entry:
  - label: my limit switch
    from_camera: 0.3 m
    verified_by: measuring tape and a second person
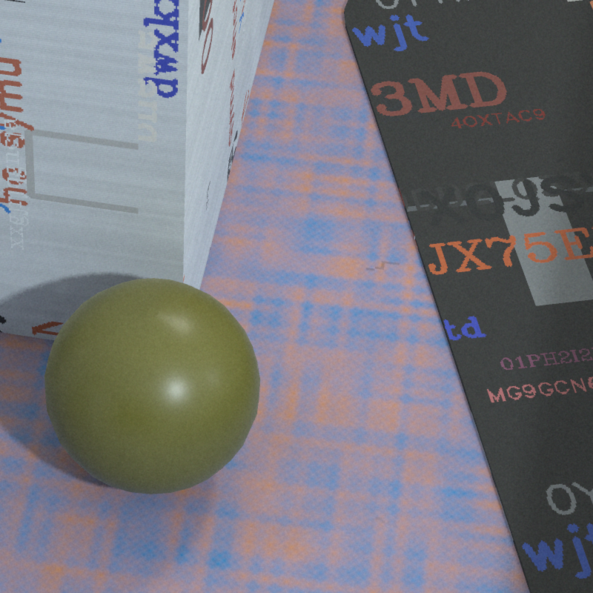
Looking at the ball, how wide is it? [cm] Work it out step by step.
Depth ≈ 46.7 cm
Edges: (54, 428), (251, 344)
Span in pixels = √((251 - 54)² + (428 - 344)²) = 214 px
Focal length ≈ 2390 px
Actual span = depth × span in pixels / focal length = 46.7 × 214 / 2390 = 4.2 cm
